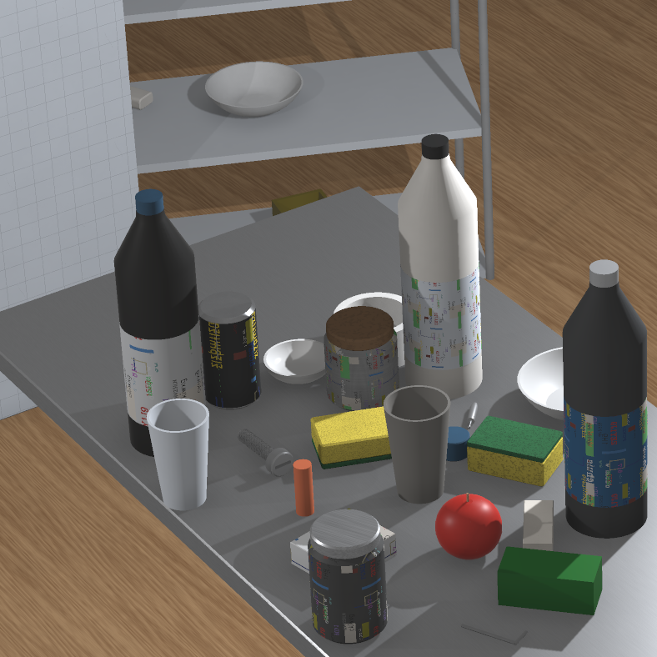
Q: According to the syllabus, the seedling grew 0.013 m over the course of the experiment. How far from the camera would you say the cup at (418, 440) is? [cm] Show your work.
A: Real size ≈ 12.8 cm
Edge pixels: (416, 385), (416, 503)
Apparent size = 503 - 385 = 118 px
Focal length ≈ 3720 px
Depth = focal length * real size / apparent size = 3720 * 12.8 / 118 = 403.5 cm
